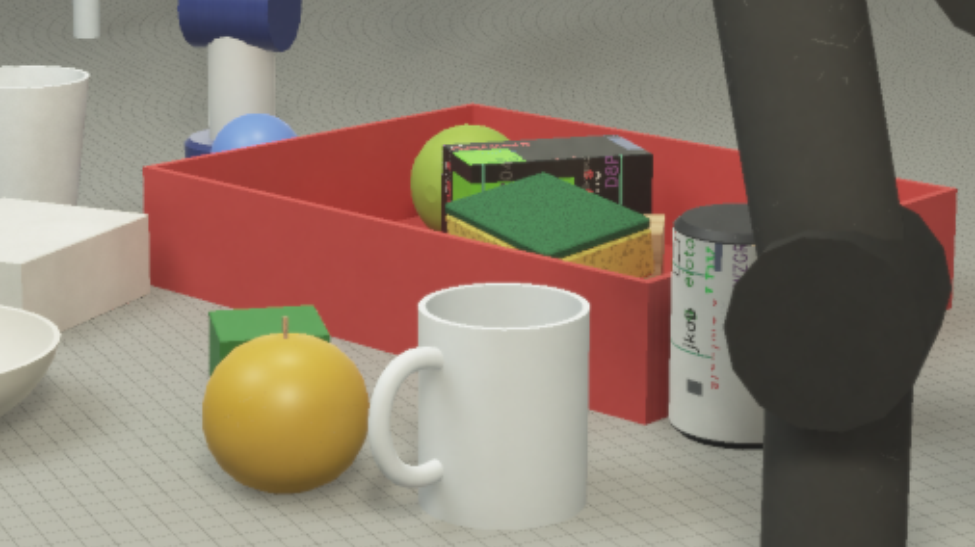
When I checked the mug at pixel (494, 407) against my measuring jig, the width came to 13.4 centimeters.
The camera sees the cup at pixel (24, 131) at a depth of 194.3 centimeters.
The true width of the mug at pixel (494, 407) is 13.4 centimeters.
